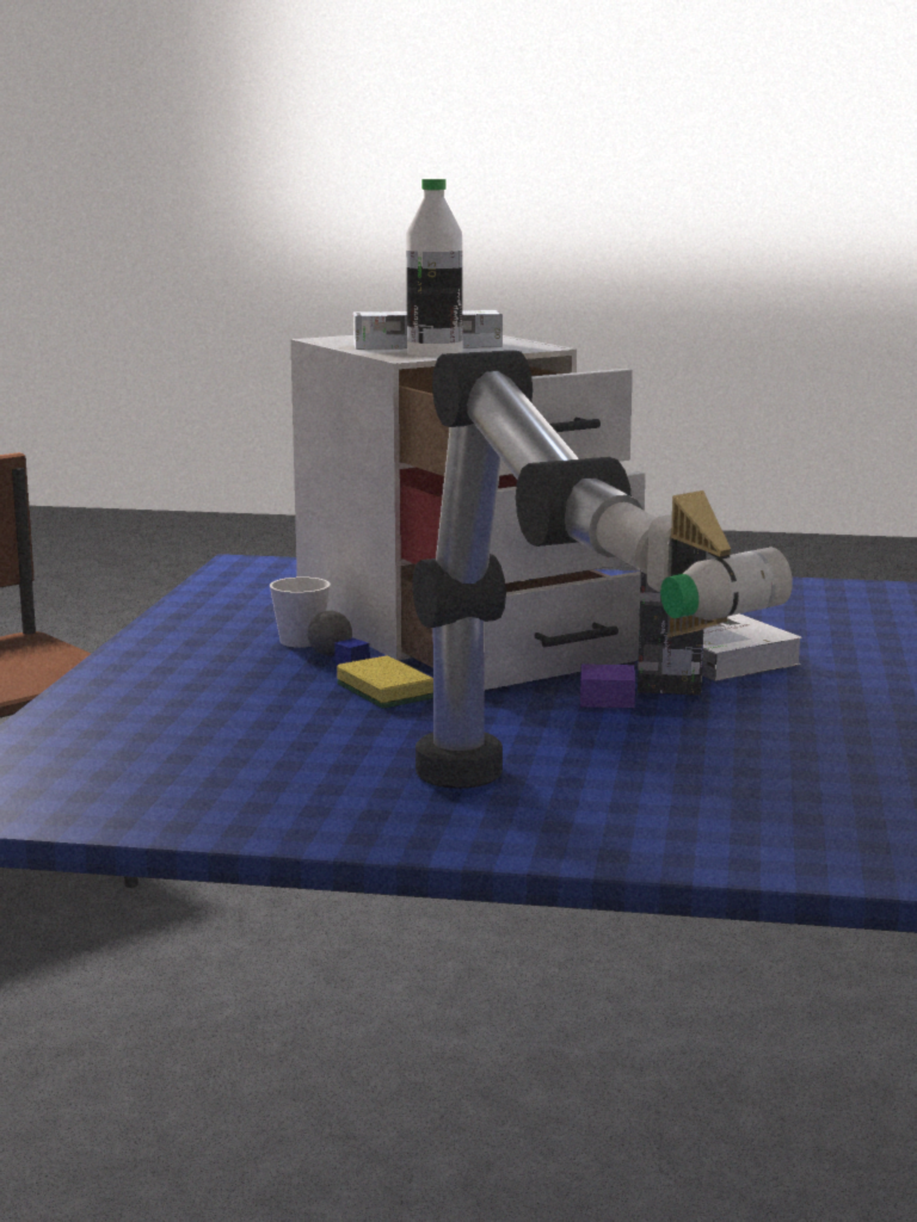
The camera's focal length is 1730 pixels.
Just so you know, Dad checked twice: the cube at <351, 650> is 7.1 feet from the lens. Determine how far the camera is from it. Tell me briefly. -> Based on your figure, 7.1 feet.
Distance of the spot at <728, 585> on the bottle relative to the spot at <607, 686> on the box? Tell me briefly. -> Straight line: 2.6 feet.
